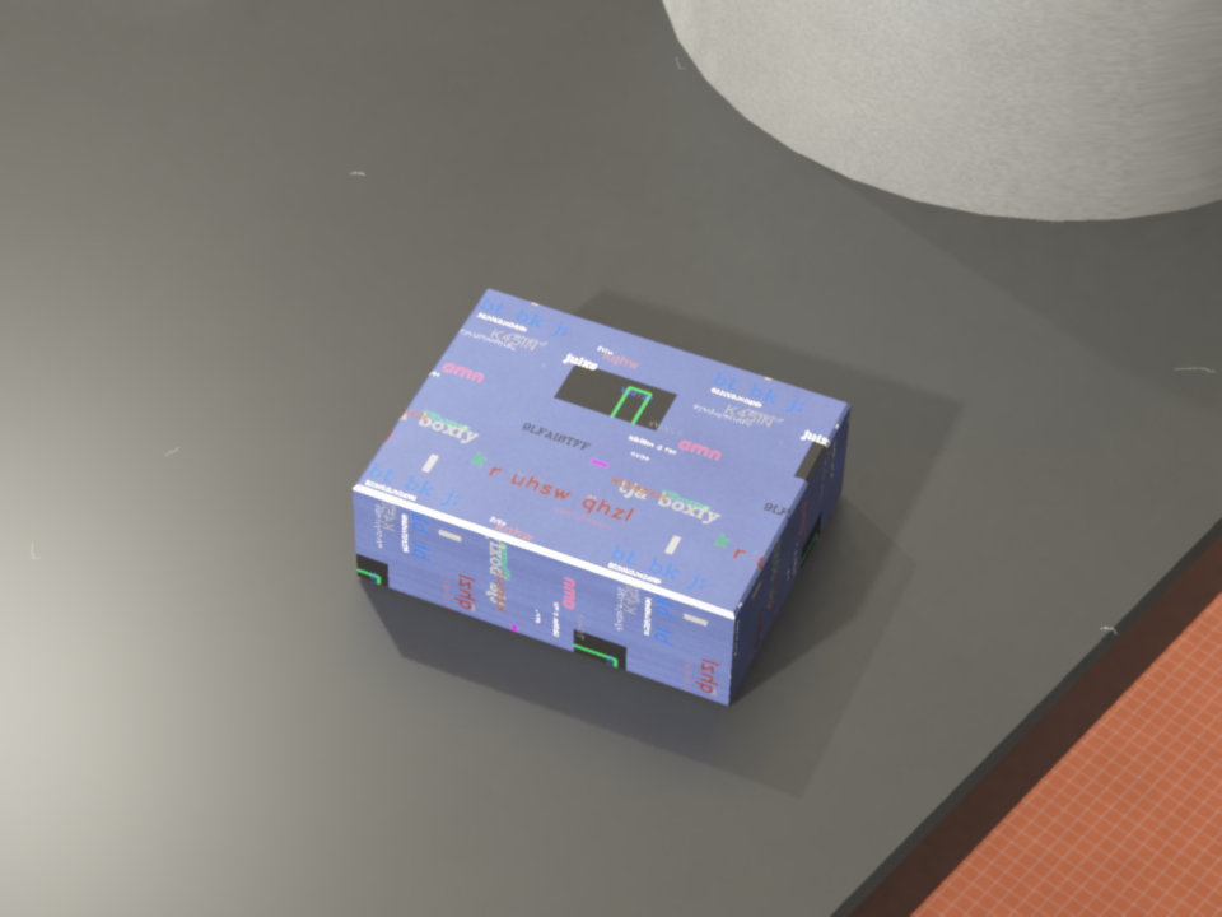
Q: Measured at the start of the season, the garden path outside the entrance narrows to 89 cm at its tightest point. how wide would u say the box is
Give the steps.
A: Depth ≈ 69.6 cm
Edge pixels: (400, 419), (805, 560)
Span in pixels = √((805 − 400)² + (560 − 419)²) = 429 px
Focal length ≈ 3250 px
True span = depth × span in pixels / focal length = 69.6 × 429 / 3250 = 9.2 cm
